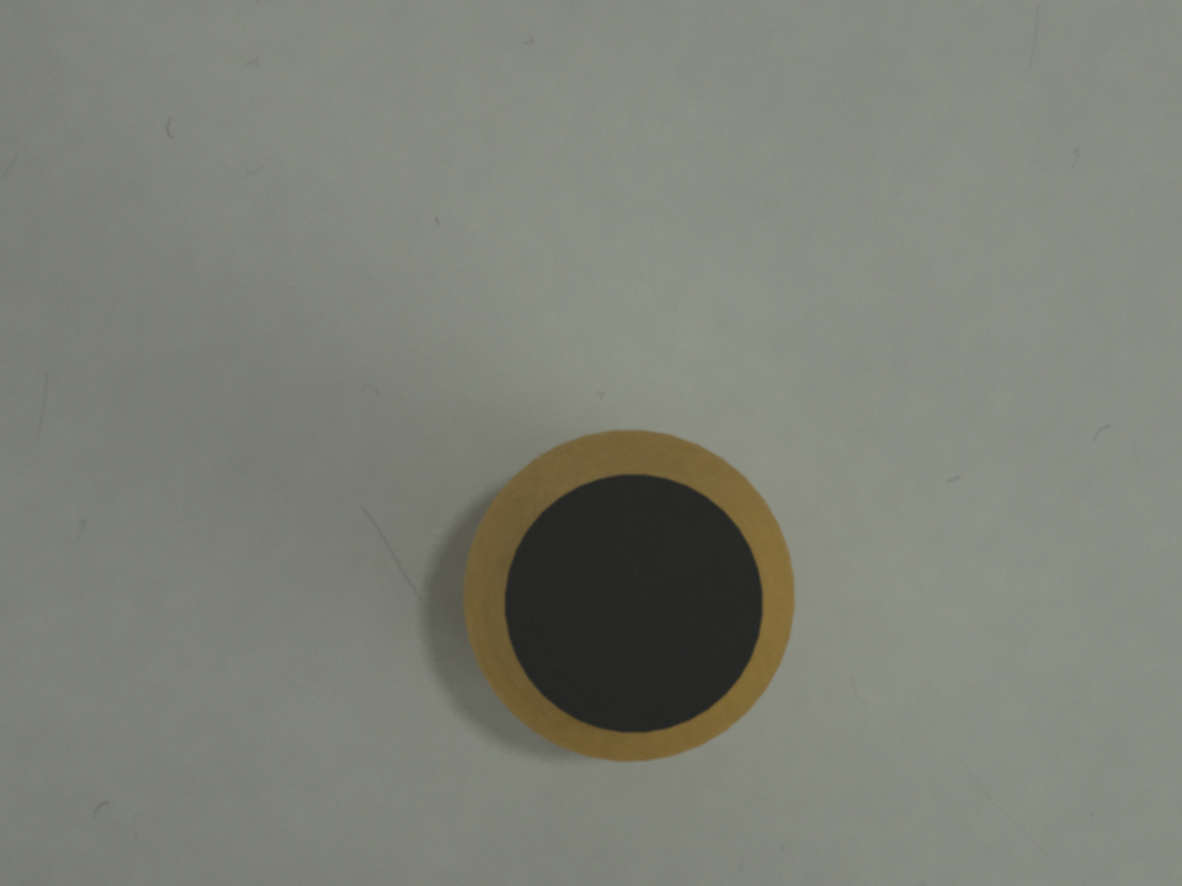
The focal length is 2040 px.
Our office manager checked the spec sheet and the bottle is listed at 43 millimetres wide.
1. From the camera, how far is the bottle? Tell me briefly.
Seen from the camera, the bottle lies at a depth of 235 millimetres.
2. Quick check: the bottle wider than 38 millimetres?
Yes.
